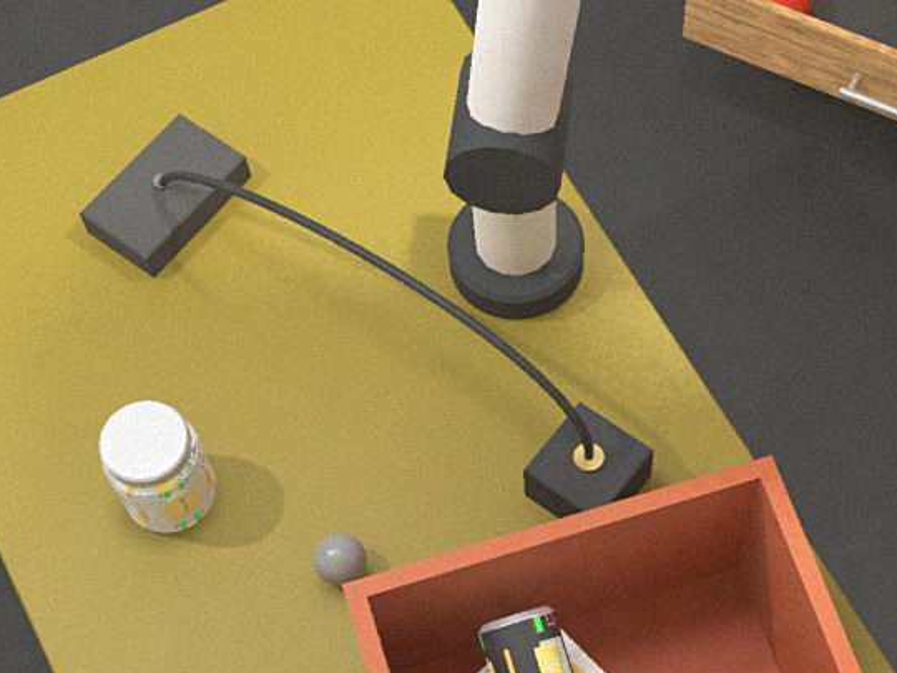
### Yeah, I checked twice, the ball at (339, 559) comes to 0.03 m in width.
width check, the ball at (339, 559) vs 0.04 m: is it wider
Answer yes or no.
No.

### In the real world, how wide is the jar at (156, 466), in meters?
0.06

